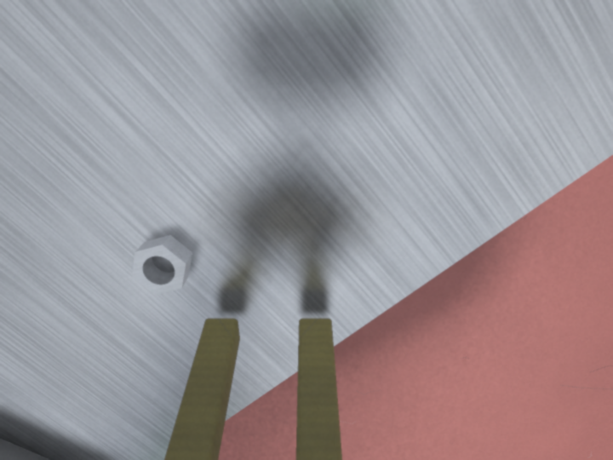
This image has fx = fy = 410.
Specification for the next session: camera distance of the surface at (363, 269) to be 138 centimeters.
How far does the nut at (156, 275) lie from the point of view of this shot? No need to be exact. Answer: It's roughly 11 centimeters from the lens.
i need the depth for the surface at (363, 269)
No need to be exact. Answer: Approximately 11 centimeters.
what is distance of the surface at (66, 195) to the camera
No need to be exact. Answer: 10 centimeters.
